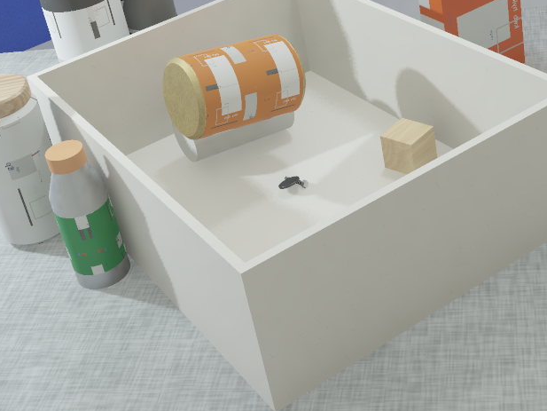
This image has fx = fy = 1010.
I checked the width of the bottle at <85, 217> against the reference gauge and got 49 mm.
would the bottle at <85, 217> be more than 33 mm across yes
